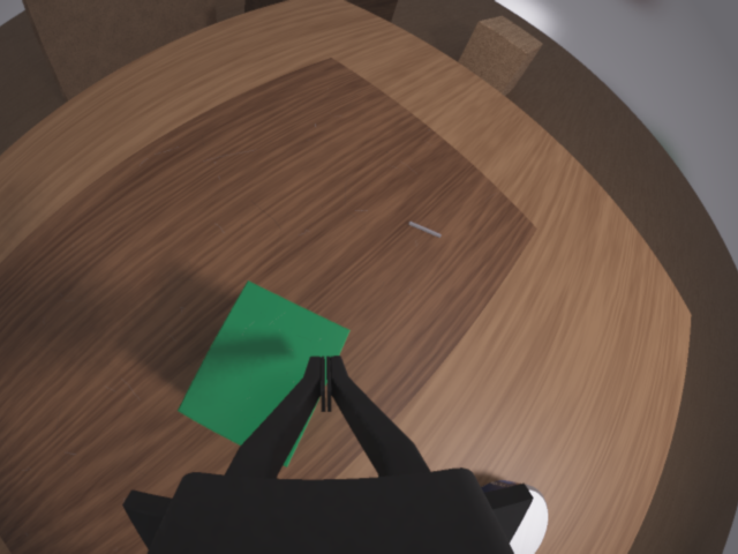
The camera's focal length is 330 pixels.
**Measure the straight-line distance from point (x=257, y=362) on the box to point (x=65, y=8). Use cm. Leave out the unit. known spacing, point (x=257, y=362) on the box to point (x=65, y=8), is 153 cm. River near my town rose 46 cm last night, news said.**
153

